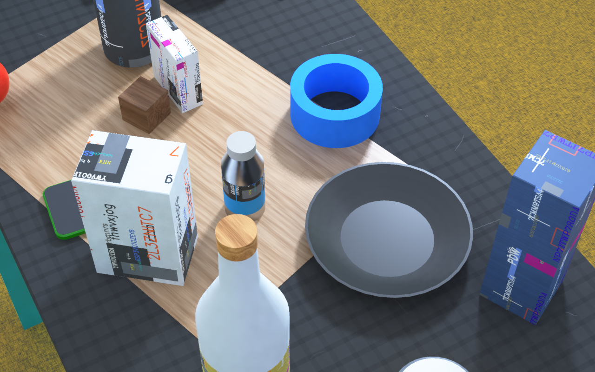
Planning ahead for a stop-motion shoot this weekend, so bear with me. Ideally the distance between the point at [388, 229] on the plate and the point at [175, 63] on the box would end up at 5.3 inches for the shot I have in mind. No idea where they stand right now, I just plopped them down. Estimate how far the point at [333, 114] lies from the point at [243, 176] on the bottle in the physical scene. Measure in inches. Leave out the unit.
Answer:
6.1
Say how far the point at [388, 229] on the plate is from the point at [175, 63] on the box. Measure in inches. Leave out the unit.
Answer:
12.1
